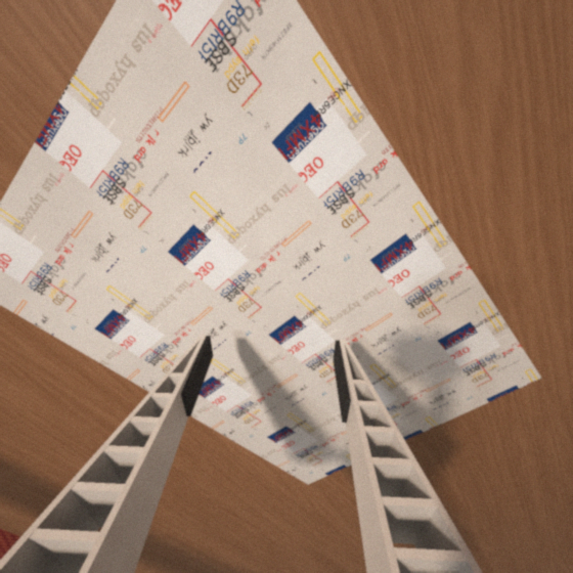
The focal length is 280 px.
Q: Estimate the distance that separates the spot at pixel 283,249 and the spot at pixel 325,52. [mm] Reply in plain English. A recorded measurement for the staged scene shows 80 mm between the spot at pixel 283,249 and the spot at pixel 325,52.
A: A string stretched from the spot at pixel 283,249 to the spot at pixel 325,52 would measure 80 mm.
